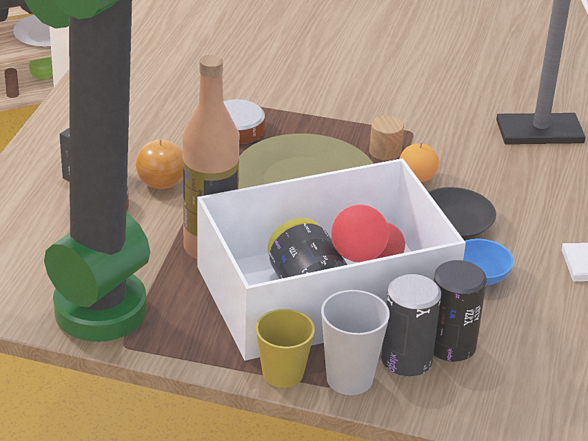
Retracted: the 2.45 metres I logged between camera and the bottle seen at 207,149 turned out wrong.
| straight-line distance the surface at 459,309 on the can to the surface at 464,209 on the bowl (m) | 0.34 |
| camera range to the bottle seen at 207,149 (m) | 1.9 |
